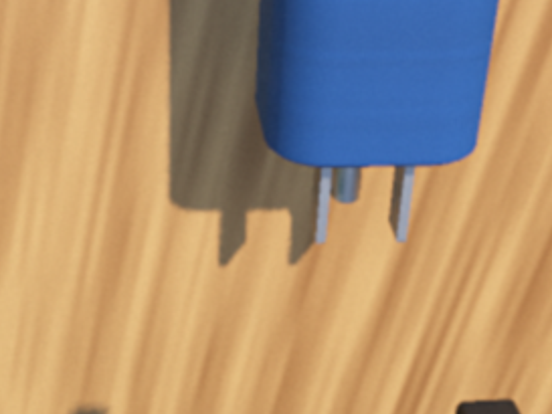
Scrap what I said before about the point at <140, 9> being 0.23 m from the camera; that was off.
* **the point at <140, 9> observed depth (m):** 0.176
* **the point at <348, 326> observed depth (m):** 0.215
